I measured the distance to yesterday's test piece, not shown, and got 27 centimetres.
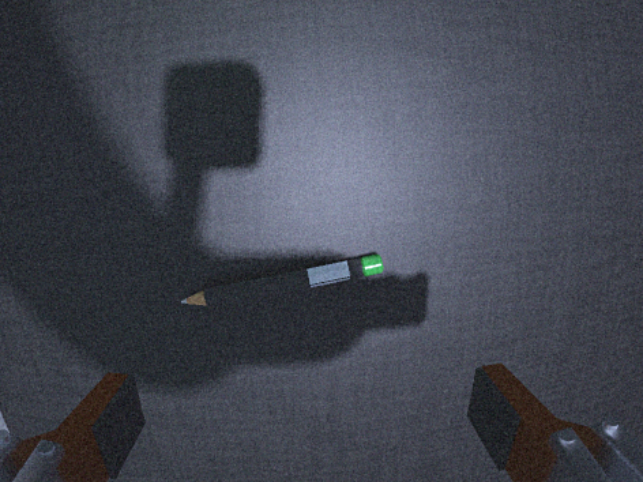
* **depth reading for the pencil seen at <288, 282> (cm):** 19
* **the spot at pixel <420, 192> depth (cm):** 20
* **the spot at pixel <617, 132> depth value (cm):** 20
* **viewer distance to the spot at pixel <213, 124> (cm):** 18
